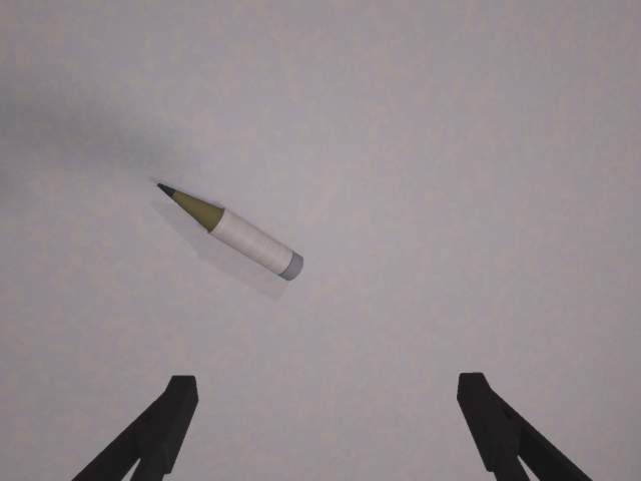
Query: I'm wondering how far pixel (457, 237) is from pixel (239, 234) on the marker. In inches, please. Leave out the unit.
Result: 6.1
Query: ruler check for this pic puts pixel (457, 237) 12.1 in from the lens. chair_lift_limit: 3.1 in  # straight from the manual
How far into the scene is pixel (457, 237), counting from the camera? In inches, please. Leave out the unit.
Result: 12.1
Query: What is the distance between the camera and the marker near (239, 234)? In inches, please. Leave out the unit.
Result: 9.4
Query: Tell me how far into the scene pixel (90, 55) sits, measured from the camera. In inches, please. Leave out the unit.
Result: 8.2
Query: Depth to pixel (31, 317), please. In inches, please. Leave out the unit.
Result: 9.2
